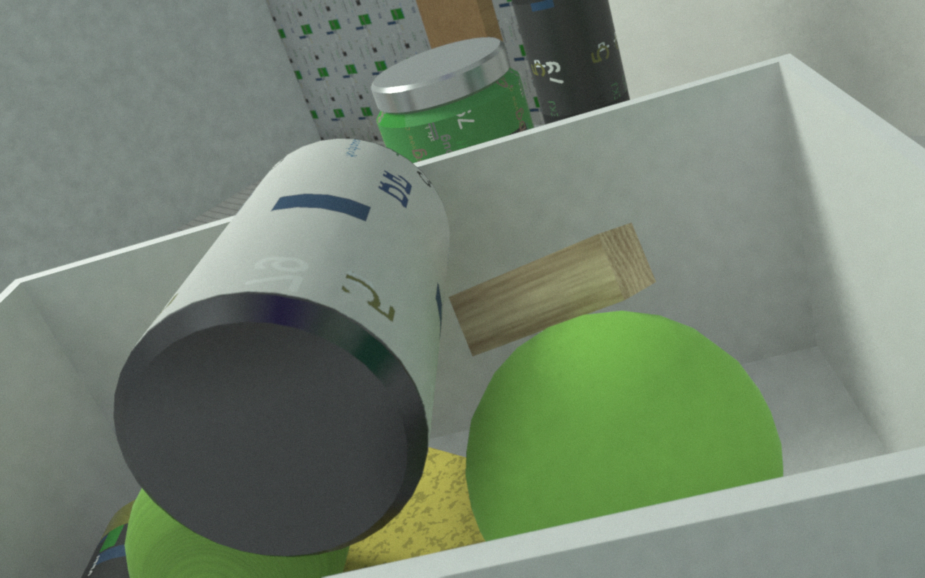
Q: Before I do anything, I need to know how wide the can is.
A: about 6.5 cm
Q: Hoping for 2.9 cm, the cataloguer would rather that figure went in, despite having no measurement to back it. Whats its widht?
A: about 6.5 cm
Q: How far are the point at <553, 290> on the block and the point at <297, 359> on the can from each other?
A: about 8 cm
